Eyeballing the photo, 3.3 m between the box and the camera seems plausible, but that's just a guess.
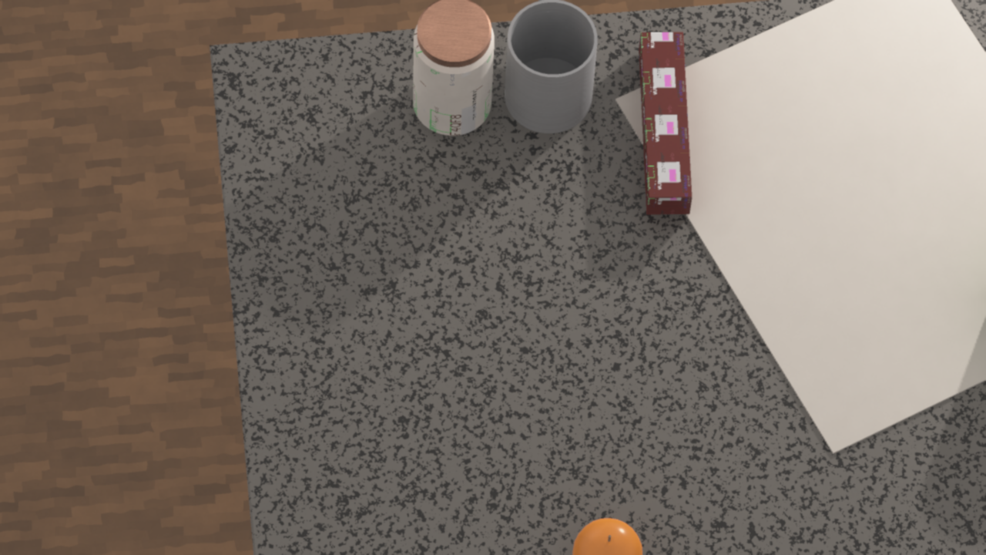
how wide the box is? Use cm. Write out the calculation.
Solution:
Distance ≈ 384.6 cm
Opposite edges: (642, 124), (687, 122)
Span in pixels = √((687 − 642)² + (124 − 122)²) = 45 px
Focal length ≈ 3950 px
Actual span = distance × span in pixels ÷ focal length = 384.6 × 45 ÷ 3950 = 4.4 cm
